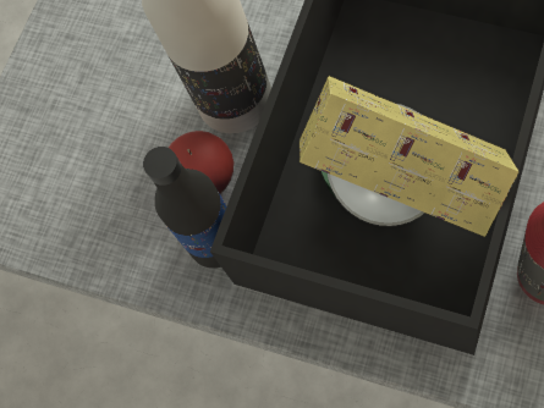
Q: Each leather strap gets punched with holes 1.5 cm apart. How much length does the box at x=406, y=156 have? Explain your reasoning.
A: Distance from the camera ~ 93.6 cm
Opposite edges: (310, 117), (504, 198)
Span in pixels = sqrt((504 - 310)**2 + (198 - 117)**2) = 210 px
Focal length ~ 1000 px
Actual span = distance from the camera * span in pixels / focal length = 93.6 * 210 / 1000 = 19.7 cm
